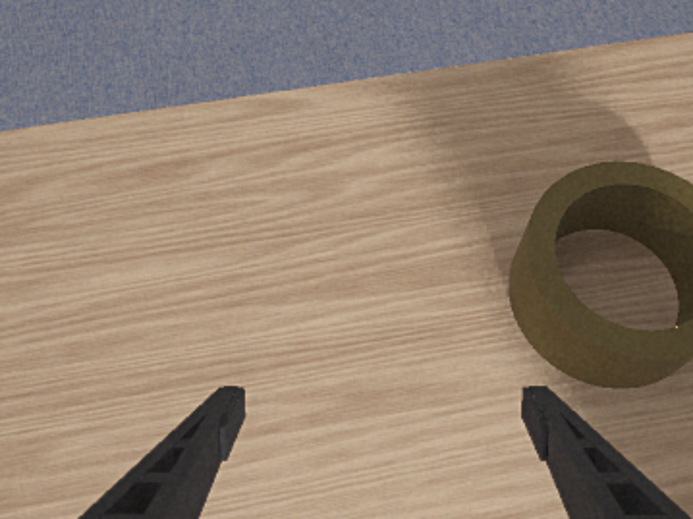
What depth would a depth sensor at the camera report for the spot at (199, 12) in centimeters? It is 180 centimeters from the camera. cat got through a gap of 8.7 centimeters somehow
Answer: 180 cm
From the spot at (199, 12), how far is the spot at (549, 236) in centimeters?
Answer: 163.5 cm
